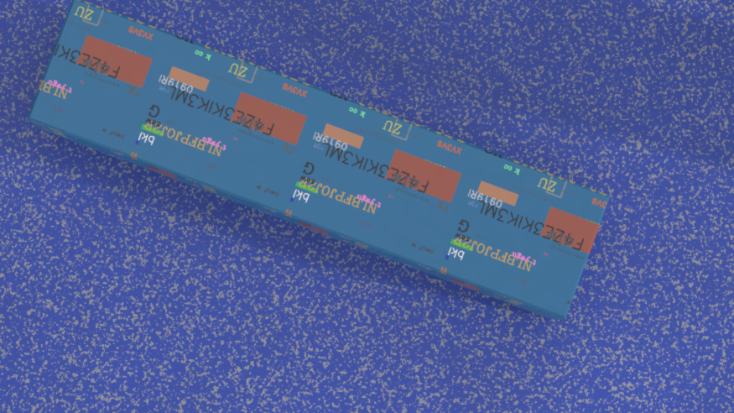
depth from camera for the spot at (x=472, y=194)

31.9 inches

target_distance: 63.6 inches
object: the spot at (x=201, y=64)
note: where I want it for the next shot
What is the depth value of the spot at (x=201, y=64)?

31.9 inches

